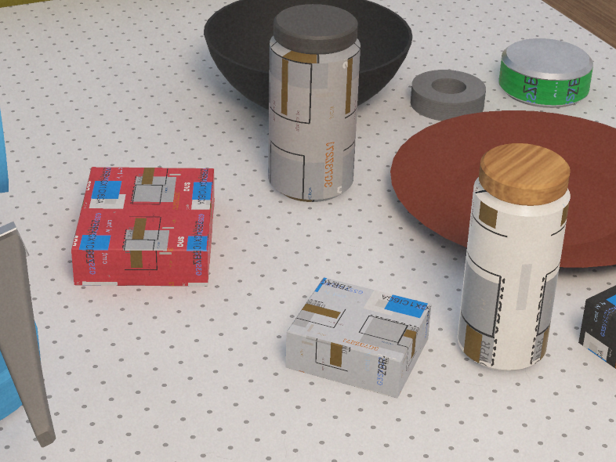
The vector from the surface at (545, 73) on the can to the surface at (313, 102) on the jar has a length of 28.6 centimeters.
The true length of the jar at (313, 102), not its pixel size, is 15.6 centimeters.
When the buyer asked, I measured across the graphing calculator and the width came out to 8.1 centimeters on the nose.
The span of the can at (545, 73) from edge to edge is 8.4 centimeters.
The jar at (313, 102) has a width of 6.8 centimeters.
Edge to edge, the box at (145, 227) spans 9.8 centimeters.
